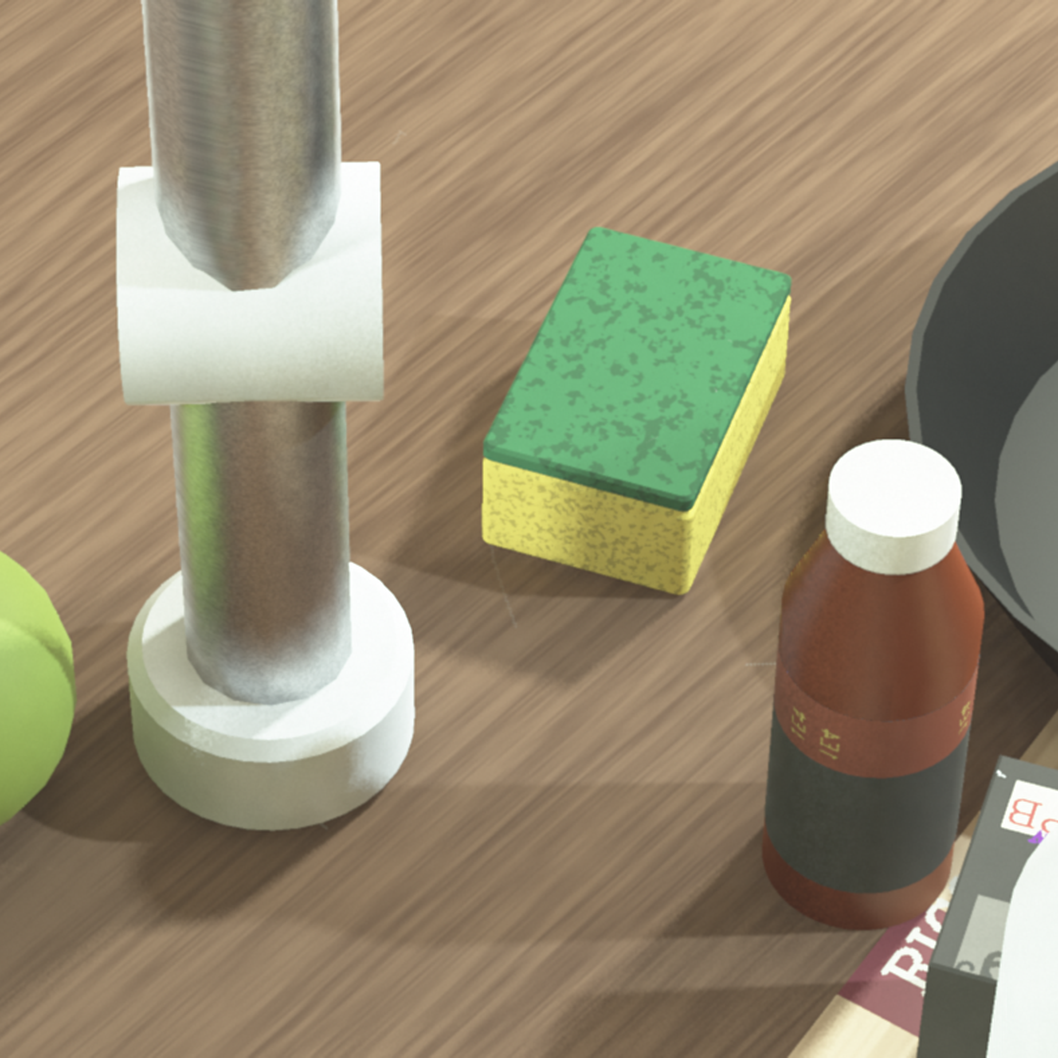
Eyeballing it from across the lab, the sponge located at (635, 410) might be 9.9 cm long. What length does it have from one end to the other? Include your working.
Depth ~ 121.8 cm
Opposite edges: (565, 563), (703, 253)
Size in pixels = sqrt((703 - 565)**2 + (563 - 253)**2) = 339 px
Focal length ~ 4550 px
Real size = depth * size in pixels / focal length = 121.8 * 339 / 4550 = 9.1 cm
